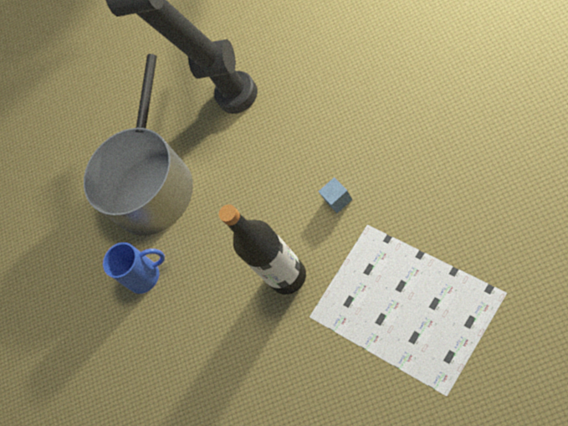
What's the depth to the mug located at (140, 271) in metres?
1.6m.
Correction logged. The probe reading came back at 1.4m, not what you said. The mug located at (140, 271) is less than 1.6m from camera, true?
Yes.
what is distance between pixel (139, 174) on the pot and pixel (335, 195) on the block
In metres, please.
0.4m.
